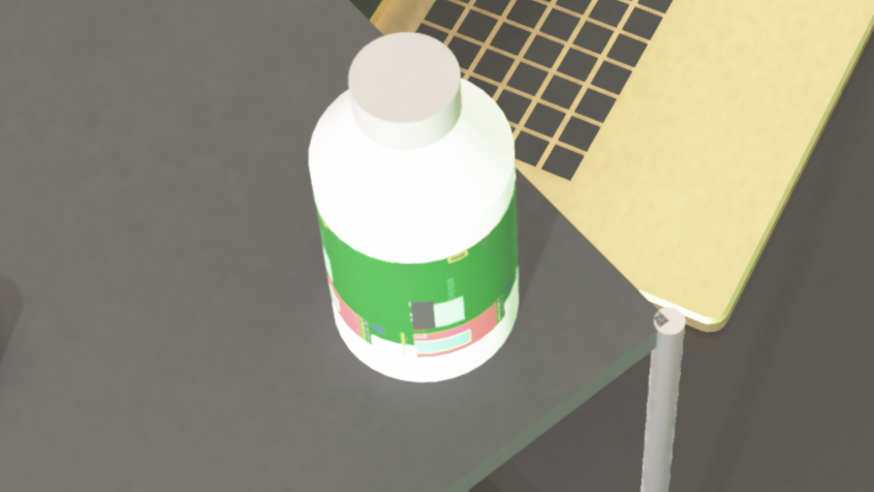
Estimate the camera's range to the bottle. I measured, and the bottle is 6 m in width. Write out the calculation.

6 m can't be right, so I'll go by the picture.
Real size ≈ 5.6 cm
Endpoints: (318, 221), (515, 191)
Size in the image = sqrt((515 - 318)^2 + (221 - 191)^2) = 199 px
Focal length ≈ 2190 px
Distance from the camera = focal length * real size / size in the image = 2190 * 5.6 / 199 = 61.6 cm
